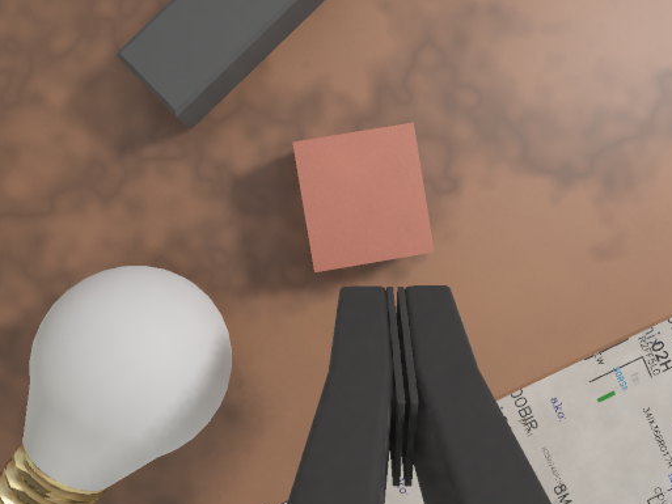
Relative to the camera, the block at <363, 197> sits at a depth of 172 millimeters.
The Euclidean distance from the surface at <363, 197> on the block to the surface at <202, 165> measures 53 millimeters.
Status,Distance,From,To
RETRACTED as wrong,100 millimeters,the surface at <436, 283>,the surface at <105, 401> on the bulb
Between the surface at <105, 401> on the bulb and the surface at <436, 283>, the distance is 101 millimeters.
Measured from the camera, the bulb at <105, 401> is 146 millimeters away.
